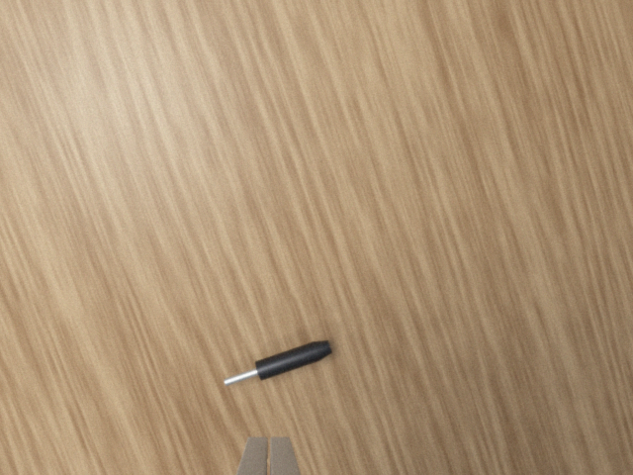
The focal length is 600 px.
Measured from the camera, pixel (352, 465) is 31.1 cm away.
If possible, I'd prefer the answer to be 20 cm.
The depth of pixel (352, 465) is 31.1 cm.
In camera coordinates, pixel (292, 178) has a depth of 29.4 cm.
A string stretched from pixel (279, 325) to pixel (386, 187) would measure 8.7 cm.
